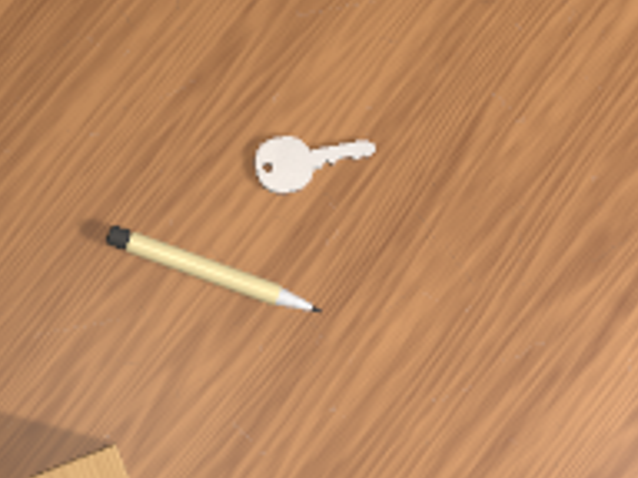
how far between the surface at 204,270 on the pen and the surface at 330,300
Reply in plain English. Close to 2 inches.
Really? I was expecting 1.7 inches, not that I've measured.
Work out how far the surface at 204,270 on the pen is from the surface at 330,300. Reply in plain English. About 2 inches, straight-line.
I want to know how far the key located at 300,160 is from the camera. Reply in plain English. I'd estimate 17.8 inches.
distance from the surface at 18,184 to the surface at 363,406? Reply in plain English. About 6.3 inches, straight-line.
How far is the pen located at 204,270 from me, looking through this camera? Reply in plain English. 17.1 inches from the camera.
